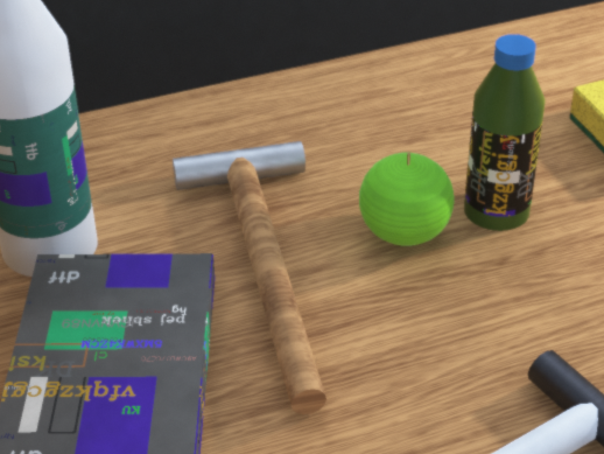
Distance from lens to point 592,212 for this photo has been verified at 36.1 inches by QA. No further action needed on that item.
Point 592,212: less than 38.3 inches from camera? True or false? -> true
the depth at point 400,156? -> The camera is 34.3 inches from point 400,156.
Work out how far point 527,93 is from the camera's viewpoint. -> The camera is 32.9 inches from point 527,93.
